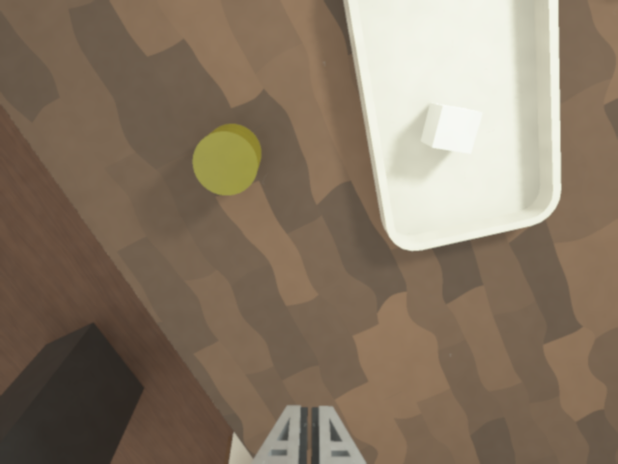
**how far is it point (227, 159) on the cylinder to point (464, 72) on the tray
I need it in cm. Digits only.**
19.6

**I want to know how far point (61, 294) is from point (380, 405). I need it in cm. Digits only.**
115.4

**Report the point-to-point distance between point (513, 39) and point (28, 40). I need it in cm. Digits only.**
36.2

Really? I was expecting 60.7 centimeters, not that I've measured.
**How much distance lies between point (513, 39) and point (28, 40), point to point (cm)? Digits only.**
36.2

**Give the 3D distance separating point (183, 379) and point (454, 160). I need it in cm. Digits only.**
128.4

